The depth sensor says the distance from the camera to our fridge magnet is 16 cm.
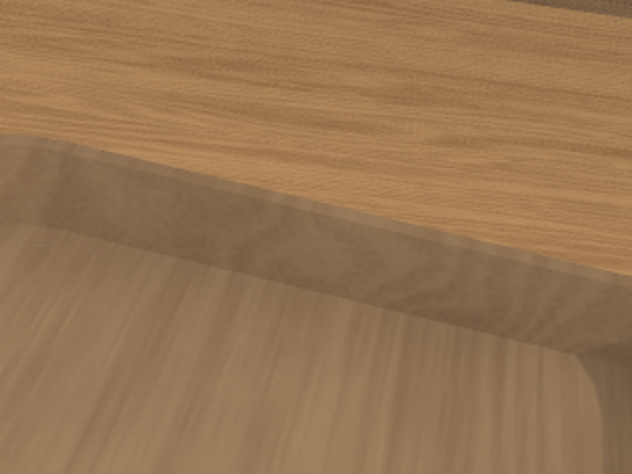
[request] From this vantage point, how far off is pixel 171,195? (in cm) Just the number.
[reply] 30.2
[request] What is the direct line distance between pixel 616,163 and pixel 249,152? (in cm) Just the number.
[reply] 15.5
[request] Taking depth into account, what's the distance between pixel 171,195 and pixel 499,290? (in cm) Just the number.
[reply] 10.6
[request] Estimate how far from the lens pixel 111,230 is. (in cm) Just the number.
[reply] 31.5
